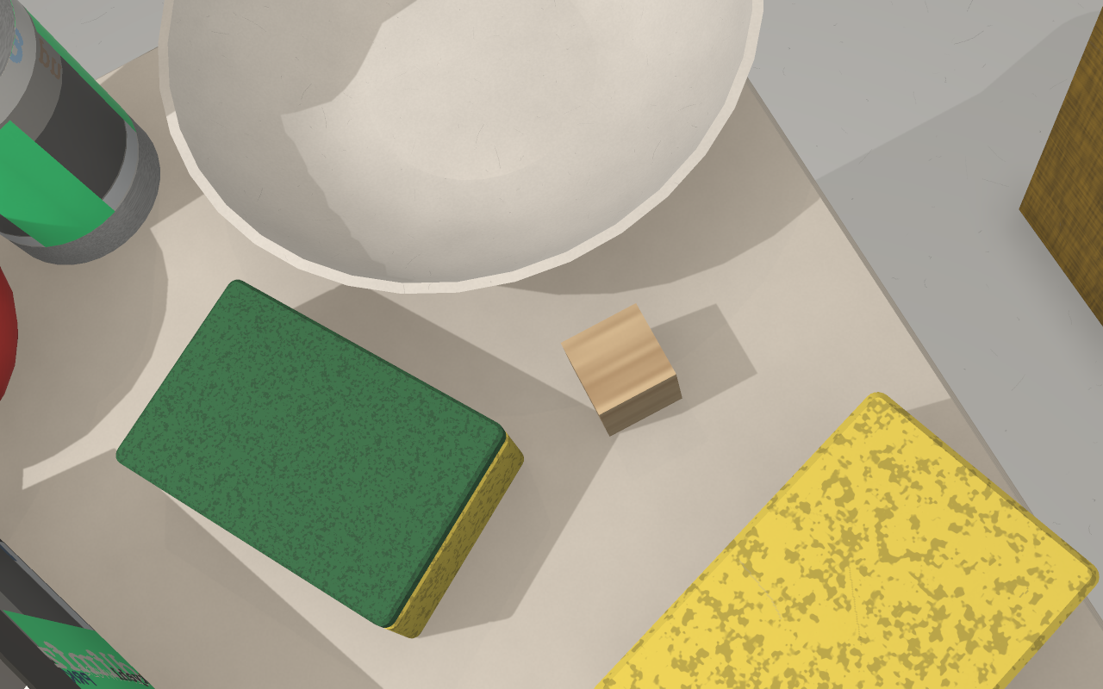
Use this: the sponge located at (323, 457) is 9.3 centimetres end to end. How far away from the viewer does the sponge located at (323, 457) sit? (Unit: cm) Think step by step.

Real size = 9.3 cm (as stated)
Edges: (177, 360), (472, 546)
Size in pixels = sqrt((472 - 177)^2 + (546 - 360)^2) = 349 px
Focal length: about 1320 px
Distance from the camera = focal length * real size / size in pixels = 1320 * 9.3 / 349 = 35.2 cm
